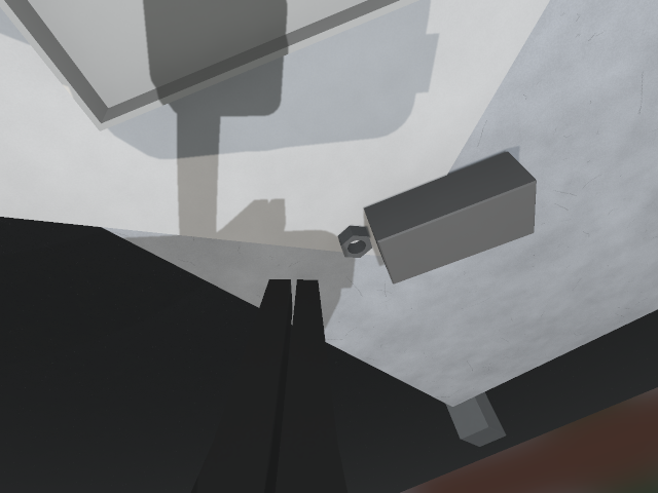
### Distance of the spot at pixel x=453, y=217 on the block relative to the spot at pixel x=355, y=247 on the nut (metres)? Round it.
0.07 m

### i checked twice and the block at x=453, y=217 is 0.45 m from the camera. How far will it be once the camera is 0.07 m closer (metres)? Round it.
It works out to 0.38 m.

